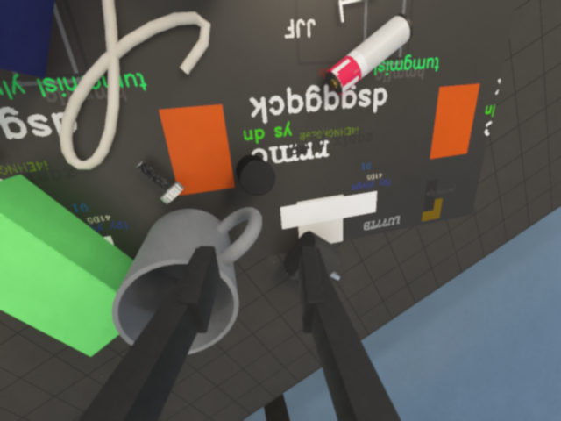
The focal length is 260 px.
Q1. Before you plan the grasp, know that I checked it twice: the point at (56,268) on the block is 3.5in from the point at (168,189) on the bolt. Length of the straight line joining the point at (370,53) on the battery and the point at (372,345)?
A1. 18.3in

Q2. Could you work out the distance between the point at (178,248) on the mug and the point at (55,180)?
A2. 4.8in

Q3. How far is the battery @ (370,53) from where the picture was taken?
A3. 7.8in

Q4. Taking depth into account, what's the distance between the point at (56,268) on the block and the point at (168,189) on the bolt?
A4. 3.5in

